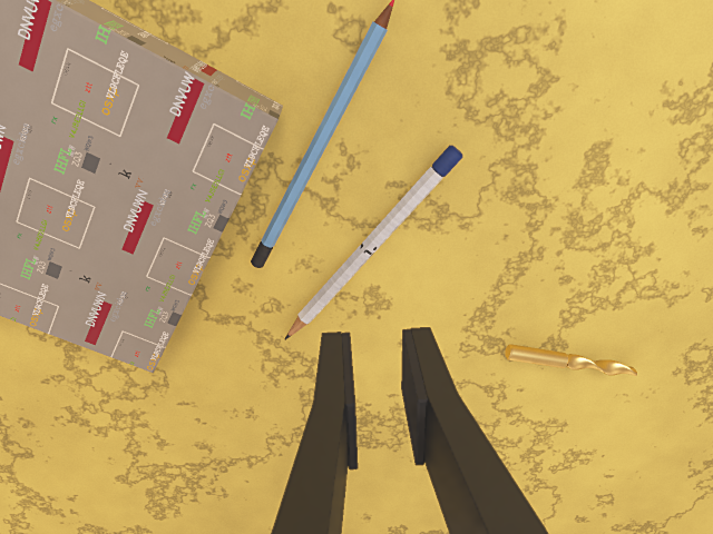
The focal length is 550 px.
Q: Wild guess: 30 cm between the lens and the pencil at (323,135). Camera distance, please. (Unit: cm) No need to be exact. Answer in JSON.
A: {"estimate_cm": 25}
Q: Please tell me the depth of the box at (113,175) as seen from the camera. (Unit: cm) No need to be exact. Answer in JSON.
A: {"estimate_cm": 23}
